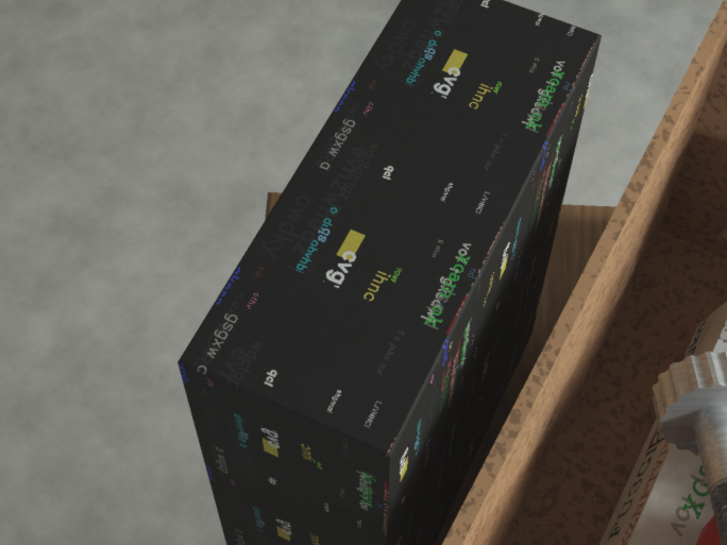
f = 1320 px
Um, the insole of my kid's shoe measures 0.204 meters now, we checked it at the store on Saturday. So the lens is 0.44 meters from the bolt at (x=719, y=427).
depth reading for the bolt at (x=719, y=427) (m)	0.44
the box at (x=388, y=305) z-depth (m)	0.364
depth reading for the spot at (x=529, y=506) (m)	0.547
